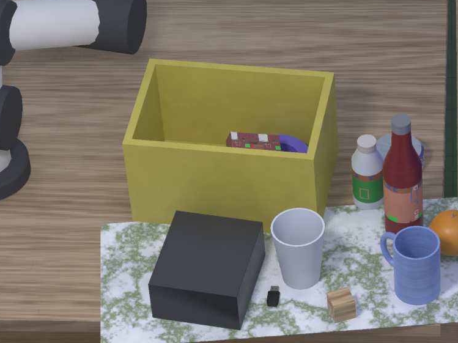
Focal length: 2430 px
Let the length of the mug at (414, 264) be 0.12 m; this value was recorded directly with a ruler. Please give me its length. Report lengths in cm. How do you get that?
Physical size ≈ 12.0 cm (from the question)
No estimate is needed, so the answer is 12.0 cm.
